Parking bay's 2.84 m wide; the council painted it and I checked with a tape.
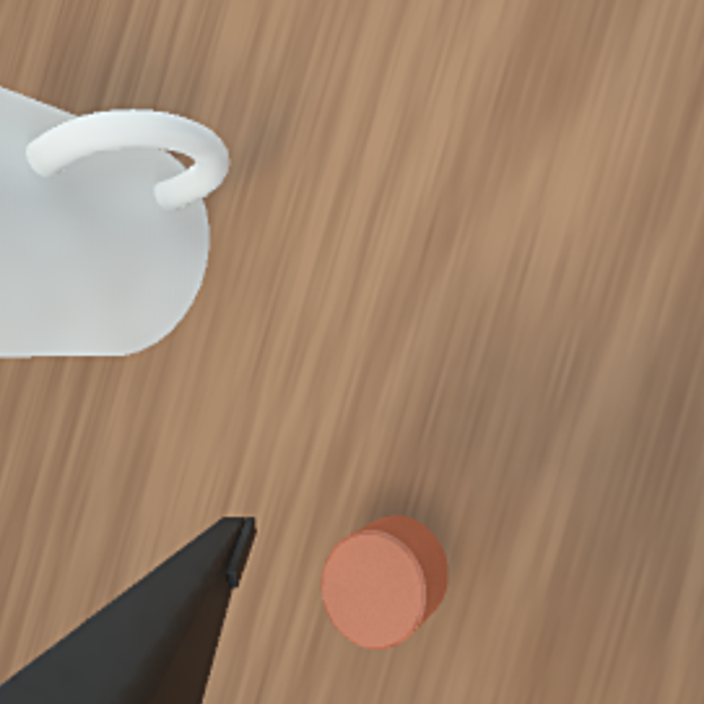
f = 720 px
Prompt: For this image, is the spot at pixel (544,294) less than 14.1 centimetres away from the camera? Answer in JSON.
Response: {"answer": false}

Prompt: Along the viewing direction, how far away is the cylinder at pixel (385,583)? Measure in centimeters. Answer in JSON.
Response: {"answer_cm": 21.2}

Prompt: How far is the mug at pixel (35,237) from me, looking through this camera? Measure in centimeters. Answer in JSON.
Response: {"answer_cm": 20.5}

